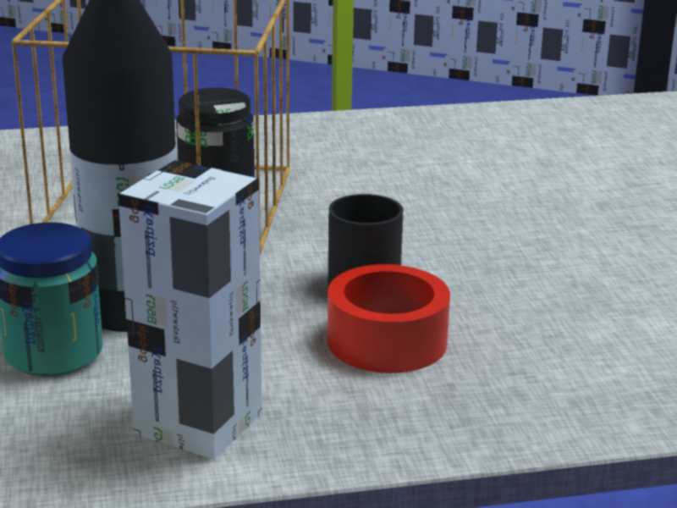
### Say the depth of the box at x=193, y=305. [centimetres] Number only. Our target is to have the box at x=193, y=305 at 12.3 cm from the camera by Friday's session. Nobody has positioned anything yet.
91.7

